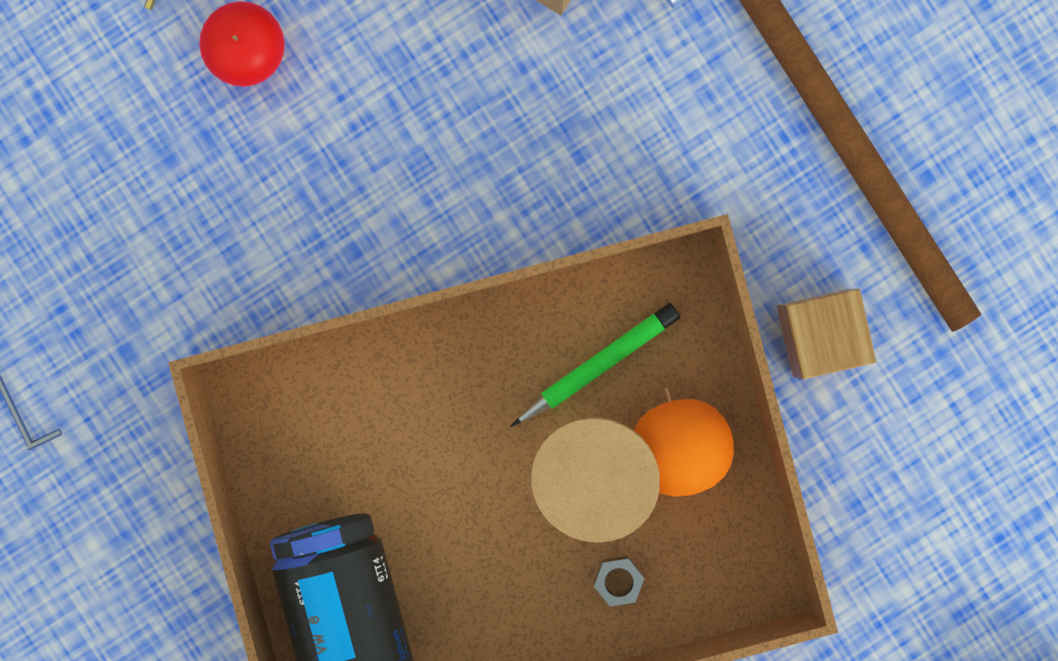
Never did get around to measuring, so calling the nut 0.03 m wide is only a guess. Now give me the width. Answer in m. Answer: Roughly 0.04 m
